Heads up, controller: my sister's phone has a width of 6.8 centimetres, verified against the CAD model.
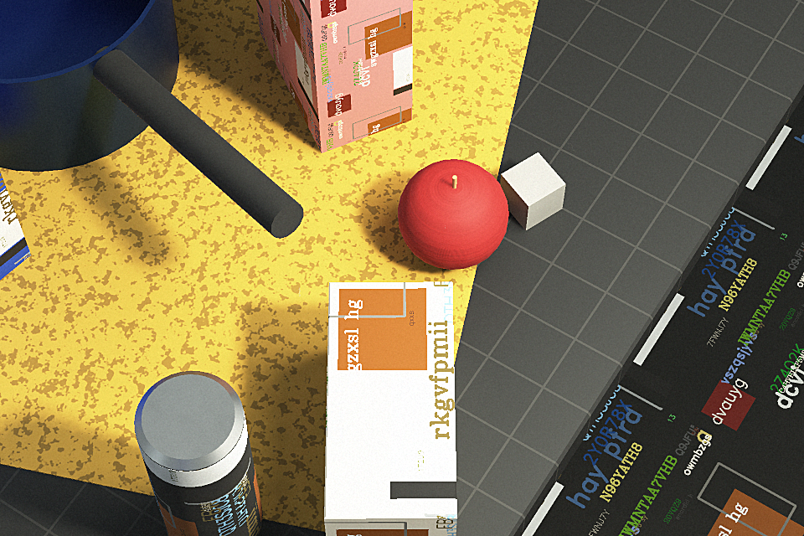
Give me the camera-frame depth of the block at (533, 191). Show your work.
True size ~ 3.5 cm
Opposite edges: (508, 205), (558, 175)
Size in the image = sqrt((558 - 508)**2 + (205 - 175)**2) = 58 px
Focal length ~ 1740 px
Distance = focal length * true size / size in the image = 1740 * 3.5 / 58 = 105.0 cm
